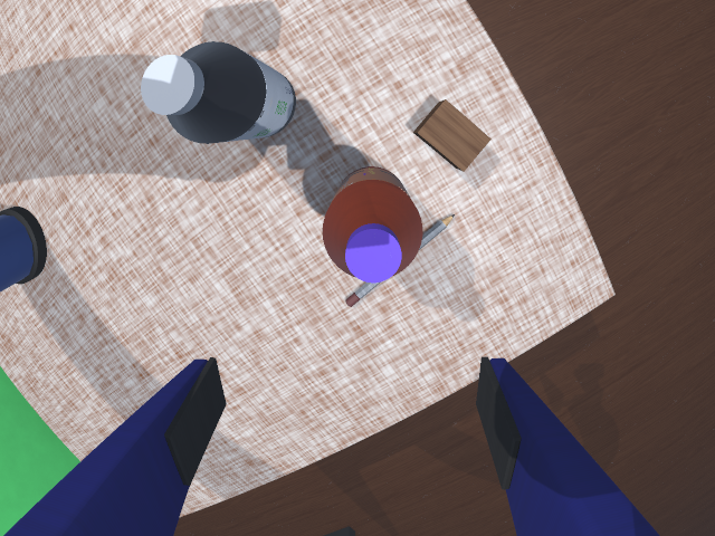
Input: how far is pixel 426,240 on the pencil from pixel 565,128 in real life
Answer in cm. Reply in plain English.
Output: Close to 110.9cm.
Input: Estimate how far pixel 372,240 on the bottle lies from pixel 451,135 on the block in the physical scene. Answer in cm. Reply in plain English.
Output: Around 16.2cm.
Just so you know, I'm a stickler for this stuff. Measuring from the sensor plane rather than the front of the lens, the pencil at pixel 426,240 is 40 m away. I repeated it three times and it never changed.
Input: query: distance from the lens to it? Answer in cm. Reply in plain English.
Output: That 40 m doesn't fit this picture. I'd estimate 40cm.
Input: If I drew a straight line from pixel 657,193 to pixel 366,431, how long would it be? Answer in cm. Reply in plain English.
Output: About 140cm, straight-line.
